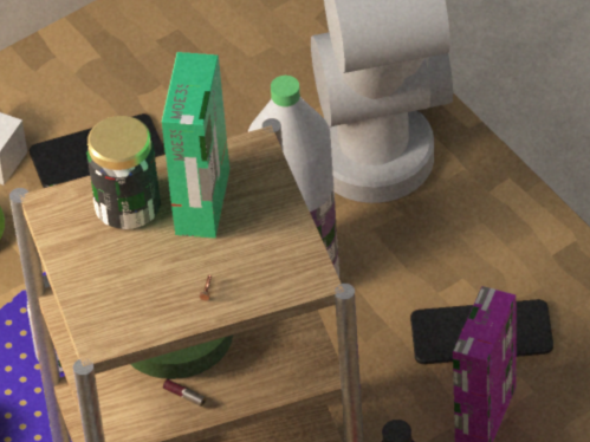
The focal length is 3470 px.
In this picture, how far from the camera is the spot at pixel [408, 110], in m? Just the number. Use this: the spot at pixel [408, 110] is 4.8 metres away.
4.8
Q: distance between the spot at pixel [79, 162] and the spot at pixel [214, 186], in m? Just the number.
0.9
